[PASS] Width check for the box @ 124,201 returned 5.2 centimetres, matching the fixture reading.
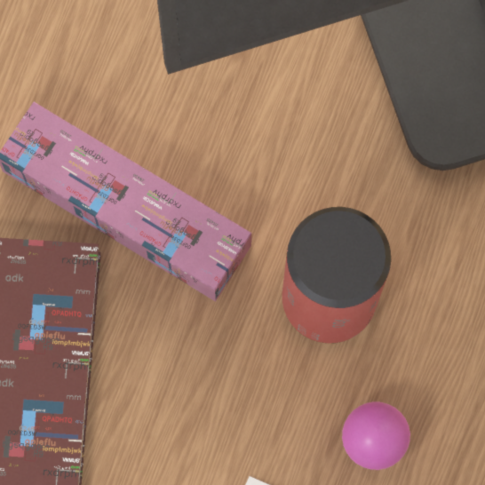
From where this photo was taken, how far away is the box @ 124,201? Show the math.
Actual size ≈ 5.2 cm (given)
Edges: (104, 233), (143, 169)
Apparent size = sqrt((143 - 104)^2 + (233 - 169)^2) = 75 px
Focal length ≈ 1740 px
Depth = focal length * actual size / apparent size = 1740 * 5.2 / 75 = 120.6 cm
